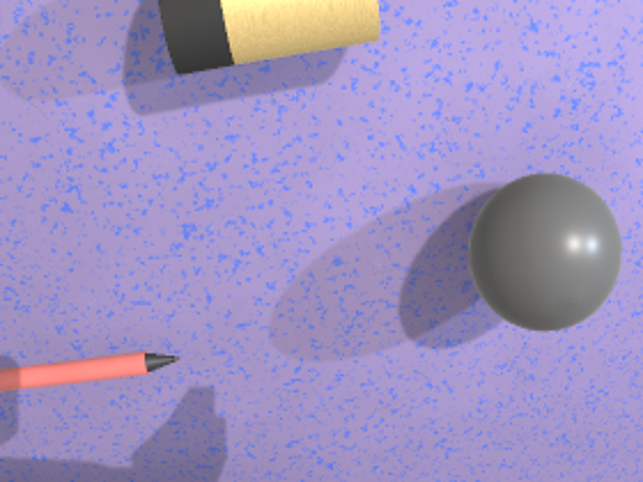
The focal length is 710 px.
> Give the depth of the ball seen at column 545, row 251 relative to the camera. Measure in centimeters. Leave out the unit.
22
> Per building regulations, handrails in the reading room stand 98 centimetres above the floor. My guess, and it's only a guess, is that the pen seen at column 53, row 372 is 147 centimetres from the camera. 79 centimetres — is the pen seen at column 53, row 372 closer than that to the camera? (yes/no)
yes
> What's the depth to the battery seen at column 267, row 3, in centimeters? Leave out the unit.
19
